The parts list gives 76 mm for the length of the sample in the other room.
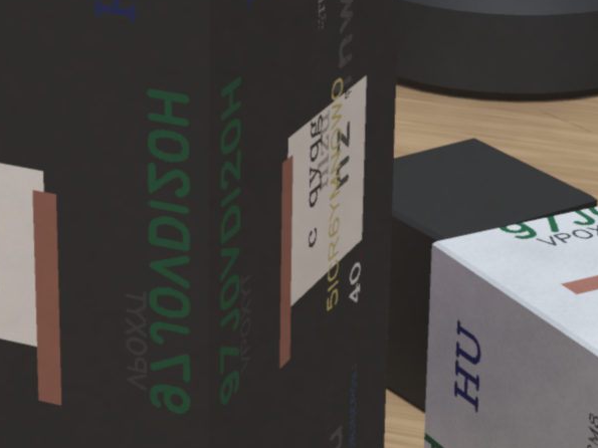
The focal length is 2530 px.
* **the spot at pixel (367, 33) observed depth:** 417 mm.
